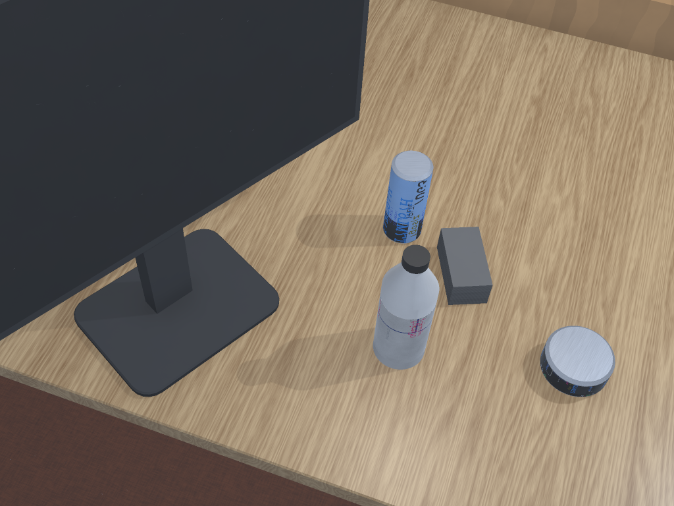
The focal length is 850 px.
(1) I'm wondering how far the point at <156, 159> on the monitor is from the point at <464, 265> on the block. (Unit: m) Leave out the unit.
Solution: 0.431
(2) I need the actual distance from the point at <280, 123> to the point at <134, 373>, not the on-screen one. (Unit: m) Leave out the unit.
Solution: 0.344
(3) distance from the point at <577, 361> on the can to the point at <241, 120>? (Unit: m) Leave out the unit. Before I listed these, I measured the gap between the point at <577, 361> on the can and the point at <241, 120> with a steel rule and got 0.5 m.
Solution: 0.5
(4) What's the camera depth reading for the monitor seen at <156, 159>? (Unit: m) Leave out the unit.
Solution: 0.889
